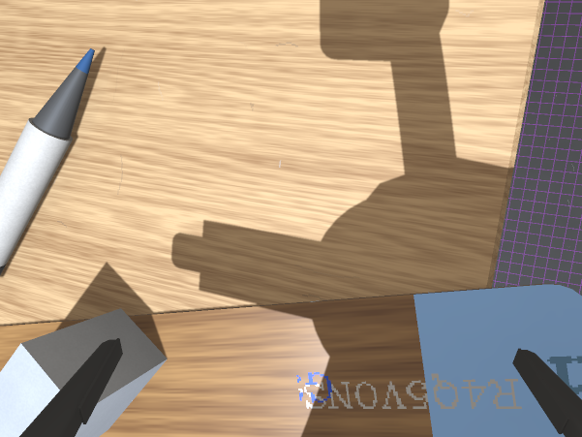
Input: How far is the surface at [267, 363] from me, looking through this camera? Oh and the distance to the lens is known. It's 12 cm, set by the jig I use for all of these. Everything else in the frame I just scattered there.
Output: 12 cm
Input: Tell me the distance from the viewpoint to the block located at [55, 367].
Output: 10.1 cm
